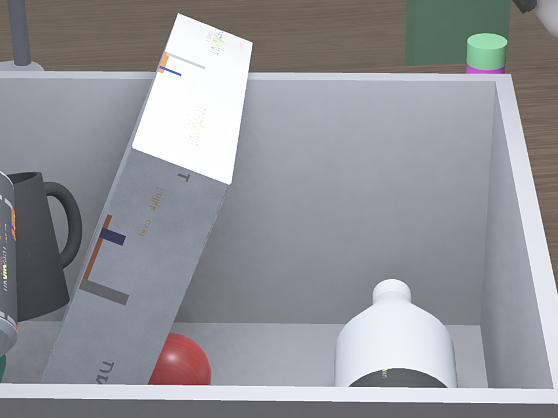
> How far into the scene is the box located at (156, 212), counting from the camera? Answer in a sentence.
I'd say 86.1 centimeters.
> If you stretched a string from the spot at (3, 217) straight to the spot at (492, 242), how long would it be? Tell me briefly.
Around 38.3 centimeters, point to point.
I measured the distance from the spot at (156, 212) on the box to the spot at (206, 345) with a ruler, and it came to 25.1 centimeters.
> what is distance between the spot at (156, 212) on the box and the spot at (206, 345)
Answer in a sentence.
The stated value is 25.1 centimeters.
